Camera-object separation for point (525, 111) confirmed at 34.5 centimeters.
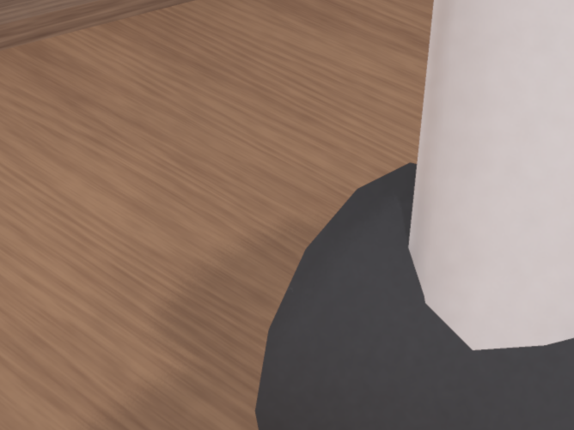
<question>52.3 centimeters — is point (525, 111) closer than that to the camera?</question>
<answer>yep</answer>
